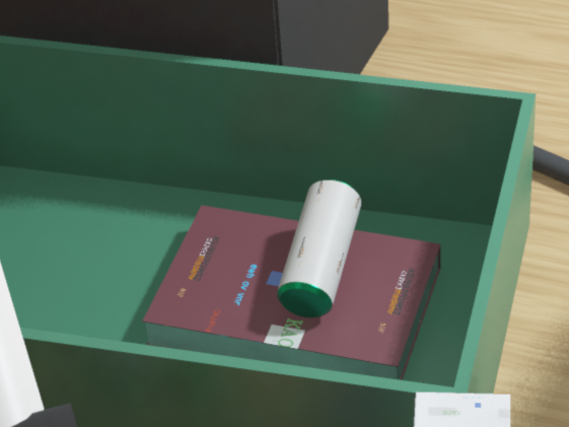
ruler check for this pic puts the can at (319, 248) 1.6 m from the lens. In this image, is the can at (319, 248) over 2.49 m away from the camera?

no

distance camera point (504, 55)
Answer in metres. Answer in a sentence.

Along the camera's viewing axis, point (504, 55) is 1.96 m out.

